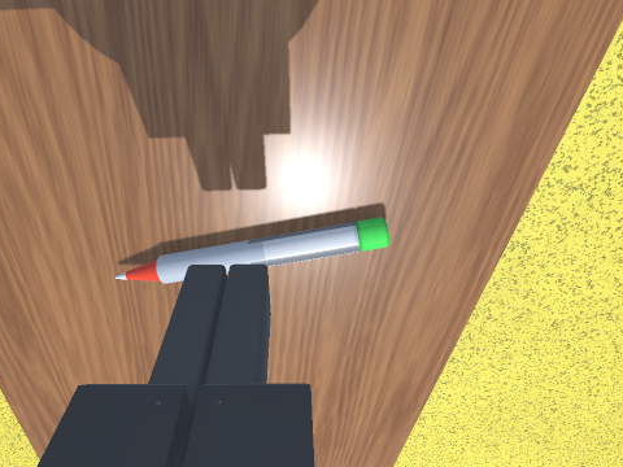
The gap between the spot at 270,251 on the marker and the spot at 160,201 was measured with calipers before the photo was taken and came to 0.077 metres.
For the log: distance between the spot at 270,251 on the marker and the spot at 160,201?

0.077 metres.

